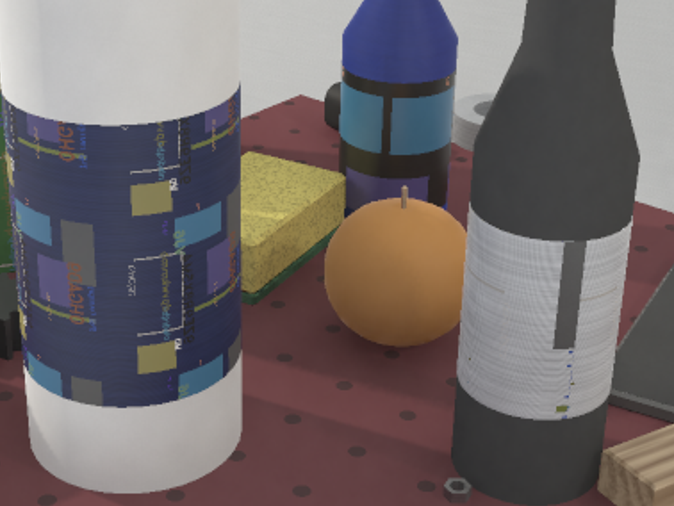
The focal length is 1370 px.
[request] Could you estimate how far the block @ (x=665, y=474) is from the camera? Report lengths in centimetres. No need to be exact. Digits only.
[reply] 52
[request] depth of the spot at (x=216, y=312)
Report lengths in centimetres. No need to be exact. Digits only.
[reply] 52
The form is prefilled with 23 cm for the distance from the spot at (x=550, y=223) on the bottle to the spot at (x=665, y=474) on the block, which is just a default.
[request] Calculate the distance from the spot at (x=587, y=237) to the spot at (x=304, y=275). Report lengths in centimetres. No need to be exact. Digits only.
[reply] 24
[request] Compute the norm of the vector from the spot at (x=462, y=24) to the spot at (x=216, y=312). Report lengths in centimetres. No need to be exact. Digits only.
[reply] 61
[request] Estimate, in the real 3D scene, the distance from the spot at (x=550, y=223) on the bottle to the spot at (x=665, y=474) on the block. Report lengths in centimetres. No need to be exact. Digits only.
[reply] 11
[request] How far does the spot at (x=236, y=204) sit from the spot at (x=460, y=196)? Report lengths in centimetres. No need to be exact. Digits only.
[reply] 29
